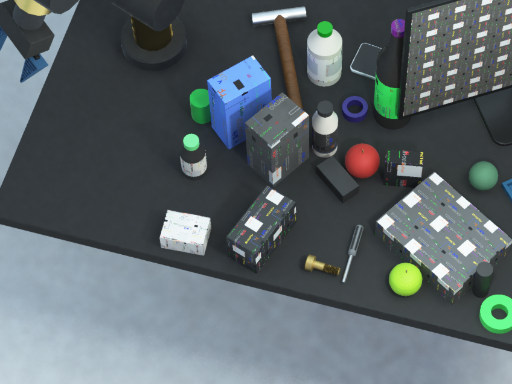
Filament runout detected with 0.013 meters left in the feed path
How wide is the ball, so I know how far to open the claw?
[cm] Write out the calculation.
Distance from the camera ≈ 317.6 cm
Edges: (468, 176), (497, 176)
Size in pixels = 497 - 468 = 29 px
Focal length ≈ 1660 px
Physical size = distance from the camera * size in pixels / focal length = 317.6 * 29 / 1660 = 5.5 cm
